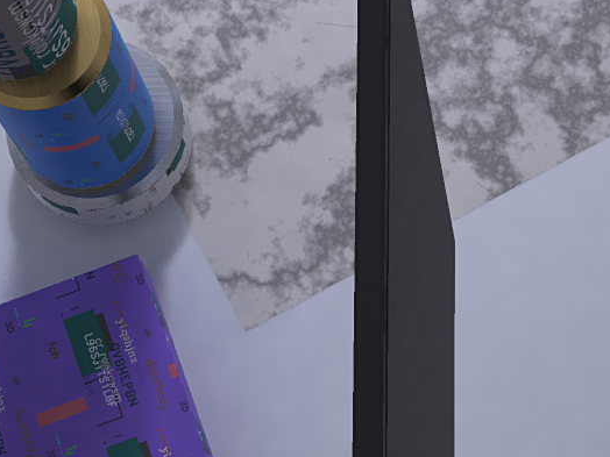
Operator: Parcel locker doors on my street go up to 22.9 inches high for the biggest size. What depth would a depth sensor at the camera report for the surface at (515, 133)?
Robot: 48.8 inches
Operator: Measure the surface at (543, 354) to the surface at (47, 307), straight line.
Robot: 9.1 inches
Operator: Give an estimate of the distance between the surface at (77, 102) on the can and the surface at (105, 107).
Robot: 1.1 inches
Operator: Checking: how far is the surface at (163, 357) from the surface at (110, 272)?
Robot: 1.9 inches
